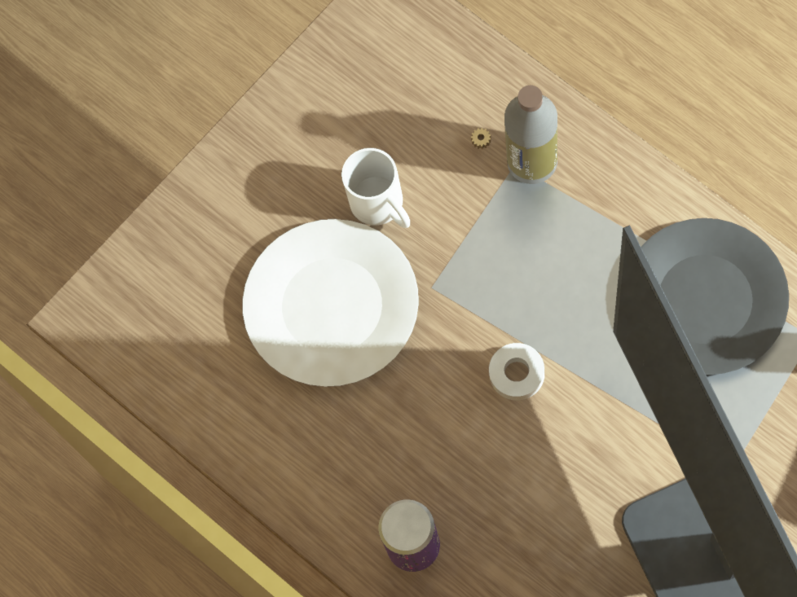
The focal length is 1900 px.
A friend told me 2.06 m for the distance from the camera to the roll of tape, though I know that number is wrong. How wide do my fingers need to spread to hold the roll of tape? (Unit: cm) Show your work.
Depth ≈ 239.7 cm
Edges: (489, 371), (543, 371)
Apparent size = 543 - 489 = 54 px
True size = depth * apparent size / focal length = 239.7 * 54 / 1900 = 6.8 cm
